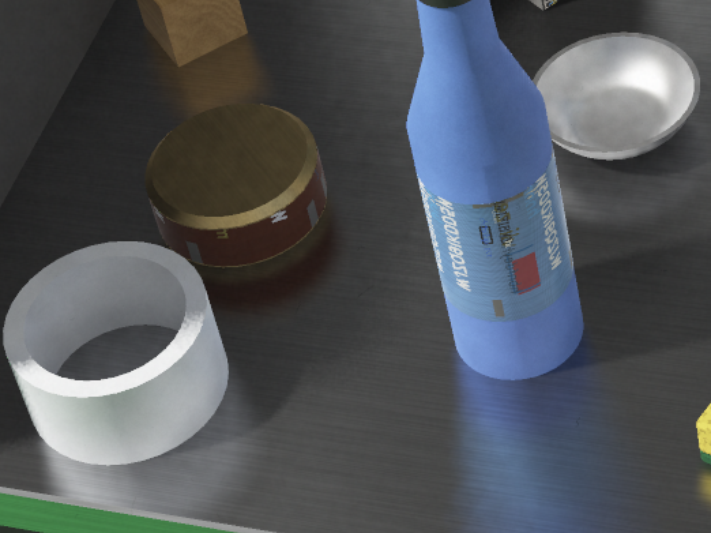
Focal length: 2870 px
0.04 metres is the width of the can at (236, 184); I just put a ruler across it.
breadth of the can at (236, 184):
0.04 metres
